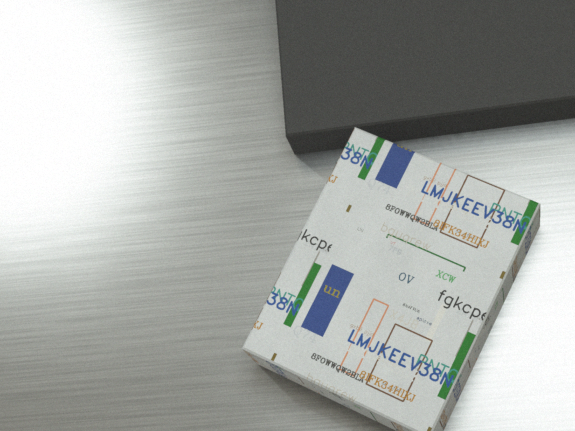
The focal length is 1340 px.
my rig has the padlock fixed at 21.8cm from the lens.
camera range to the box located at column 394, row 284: 49.2cm
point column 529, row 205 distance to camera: 49.3cm
